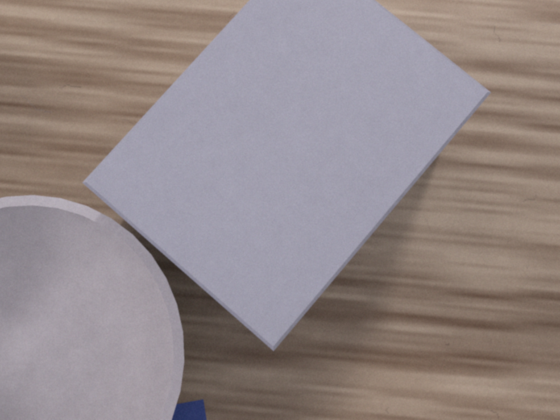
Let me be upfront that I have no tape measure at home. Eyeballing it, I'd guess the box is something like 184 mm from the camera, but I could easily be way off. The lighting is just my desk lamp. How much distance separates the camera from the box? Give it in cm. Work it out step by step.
Physical span ≈ 8.6 cm
Opposite edges: (177, 267), (391, 13)
Apparent span = √((391 - 177)² + (267 - 13)²) = 332 px
Focal length ≈ 840 px
Distance from the camera = focal length · physical span / apparent span = 840 · 8.6 / 332 = 21.8 cm
